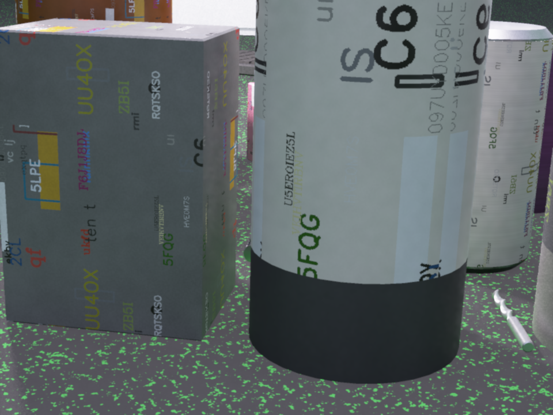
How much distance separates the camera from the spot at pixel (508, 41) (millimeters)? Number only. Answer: 411
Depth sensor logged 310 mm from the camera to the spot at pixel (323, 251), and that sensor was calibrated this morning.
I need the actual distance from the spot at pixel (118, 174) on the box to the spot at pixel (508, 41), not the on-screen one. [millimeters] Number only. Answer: 188
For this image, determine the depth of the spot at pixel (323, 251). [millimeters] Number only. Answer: 310
